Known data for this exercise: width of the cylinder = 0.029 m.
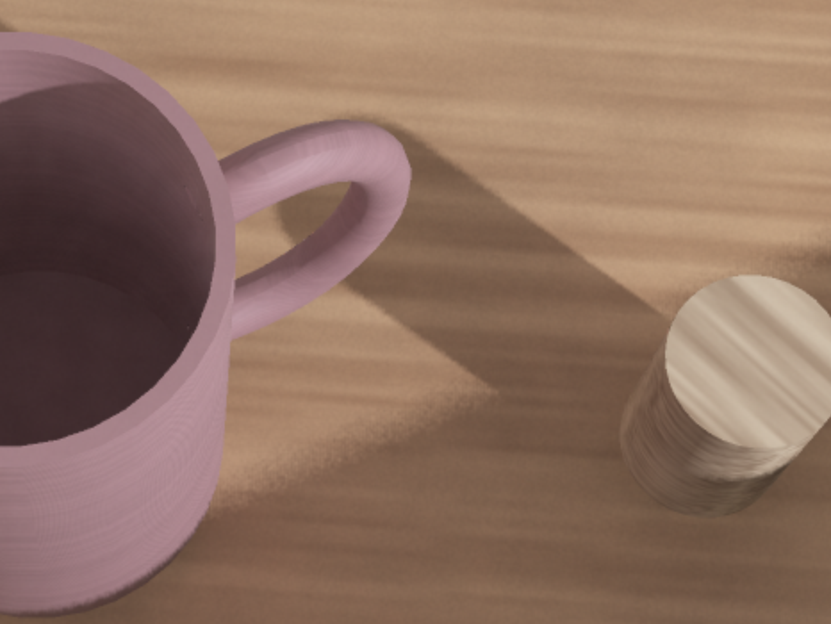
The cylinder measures 0.029 m across.
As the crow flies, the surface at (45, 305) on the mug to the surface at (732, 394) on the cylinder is 0.13 m.
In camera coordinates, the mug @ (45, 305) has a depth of 0.503 m.
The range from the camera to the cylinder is 0.451 m.
